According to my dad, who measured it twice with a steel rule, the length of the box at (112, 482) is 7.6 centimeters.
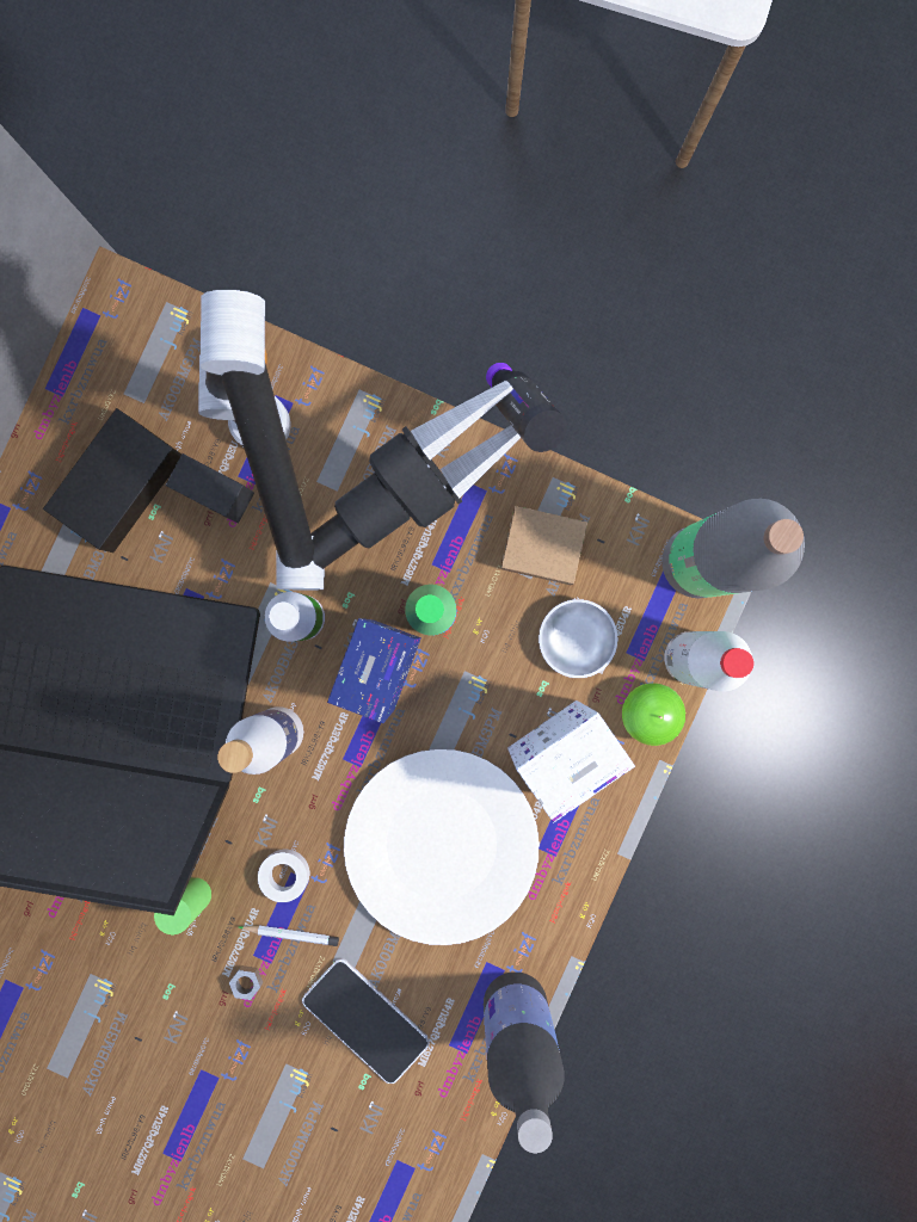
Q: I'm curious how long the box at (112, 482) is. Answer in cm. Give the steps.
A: Actual size ≈ 7.6 cm (your figure)
So the length is 7.6 cm.
